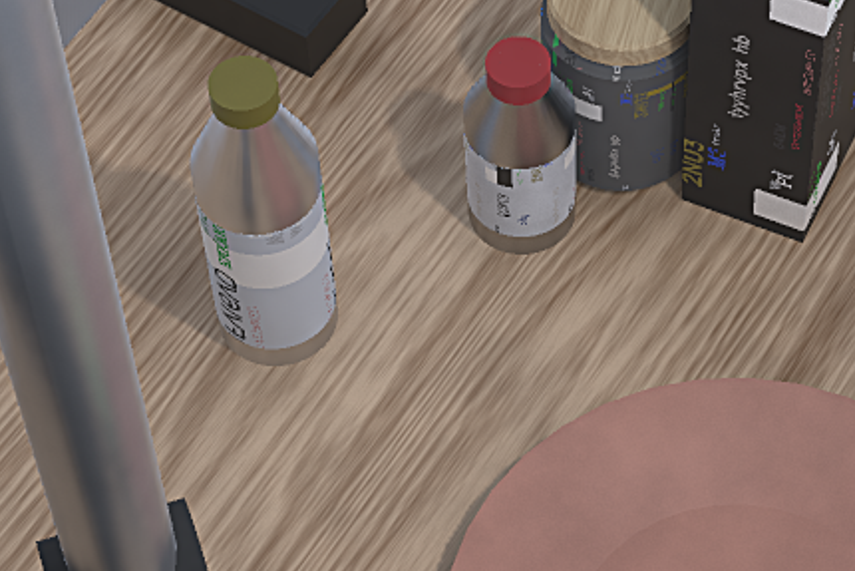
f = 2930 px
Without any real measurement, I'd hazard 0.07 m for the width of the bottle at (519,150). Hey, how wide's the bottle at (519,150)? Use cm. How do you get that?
Distance ~ 136.9 cm
Edges: (466, 145), (575, 145)
Apparent span = 575 - 466 = 109 px
Physical span = distance * apparent span / focal length = 136.9 * 109 / 2930 = 5.1 cm
